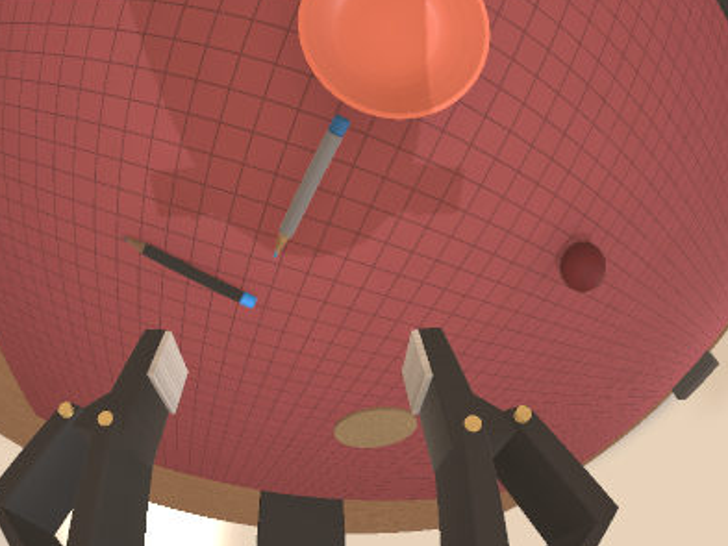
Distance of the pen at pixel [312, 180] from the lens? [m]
0.194m
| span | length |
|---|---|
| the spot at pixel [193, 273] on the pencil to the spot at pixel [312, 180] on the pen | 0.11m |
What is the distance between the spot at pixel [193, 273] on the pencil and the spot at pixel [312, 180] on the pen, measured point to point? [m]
0.11m
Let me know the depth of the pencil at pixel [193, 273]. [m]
0.217m
